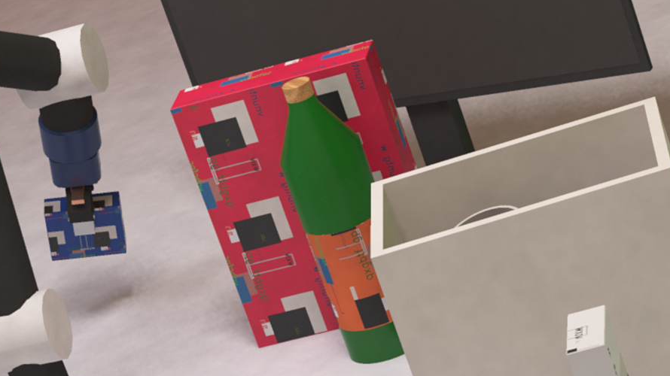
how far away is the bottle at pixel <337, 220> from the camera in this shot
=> About 337 cm
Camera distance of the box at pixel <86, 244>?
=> About 377 cm
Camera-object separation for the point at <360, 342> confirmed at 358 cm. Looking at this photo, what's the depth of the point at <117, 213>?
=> About 392 cm
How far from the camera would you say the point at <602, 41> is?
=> About 375 cm
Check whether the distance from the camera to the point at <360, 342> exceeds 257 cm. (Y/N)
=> Y
